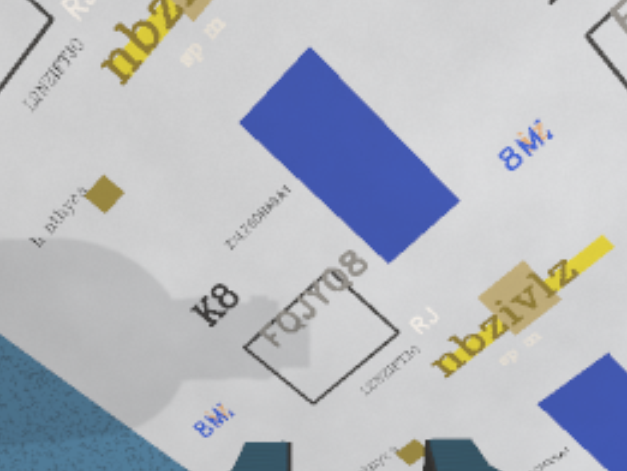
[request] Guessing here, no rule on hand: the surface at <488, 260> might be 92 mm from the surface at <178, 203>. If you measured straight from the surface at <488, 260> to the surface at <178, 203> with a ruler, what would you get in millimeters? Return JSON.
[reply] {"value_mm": 97}
